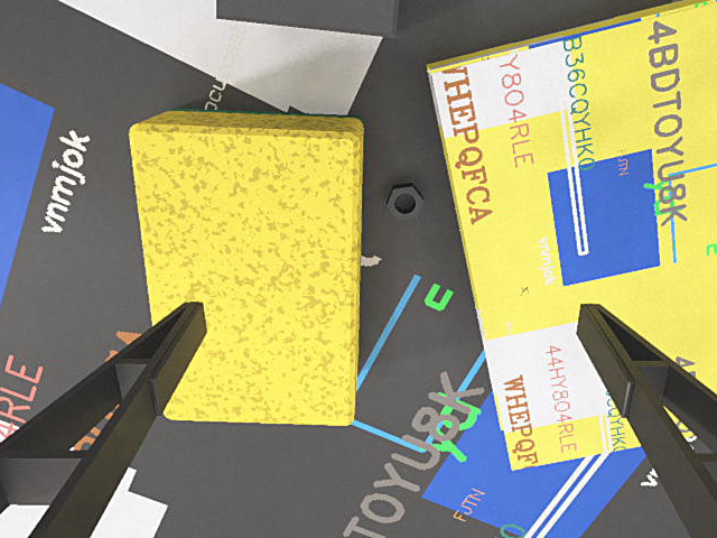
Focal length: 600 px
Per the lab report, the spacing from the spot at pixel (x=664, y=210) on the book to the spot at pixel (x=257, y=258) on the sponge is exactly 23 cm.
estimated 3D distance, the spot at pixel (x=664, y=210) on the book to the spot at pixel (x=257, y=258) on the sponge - 23 cm
